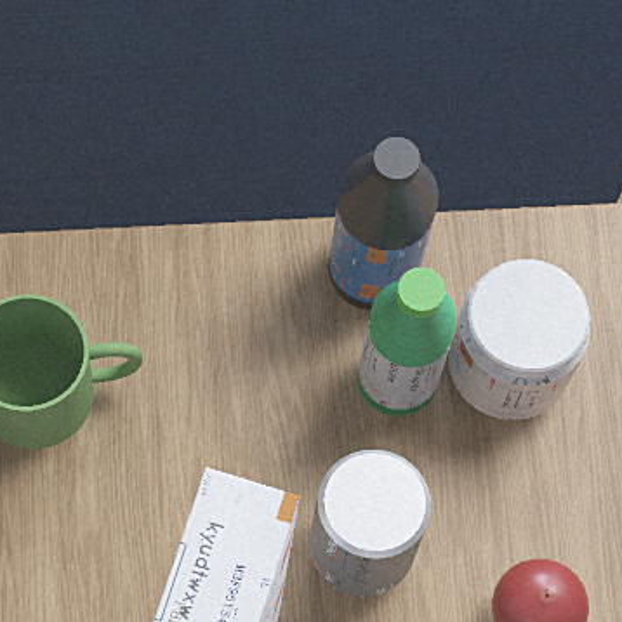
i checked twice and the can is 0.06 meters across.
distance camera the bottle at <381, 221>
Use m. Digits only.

1.21

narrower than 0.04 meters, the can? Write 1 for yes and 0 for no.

0

